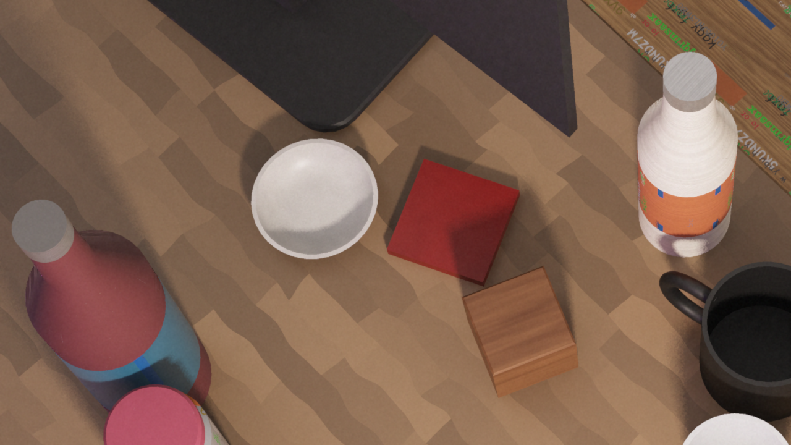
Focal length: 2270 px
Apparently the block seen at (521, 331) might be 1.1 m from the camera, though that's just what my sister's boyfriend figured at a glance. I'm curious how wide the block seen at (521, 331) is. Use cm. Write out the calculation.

Depth: about 142.2 cm
Edges: (478, 348), (564, 315)
Span in the image = sqrt((564 - 478)^2 + (348 - 315)^2) = 92 px
Real span = depth * span in the image / focal length = 142.2 * 92 / 2270 = 5.8 cm
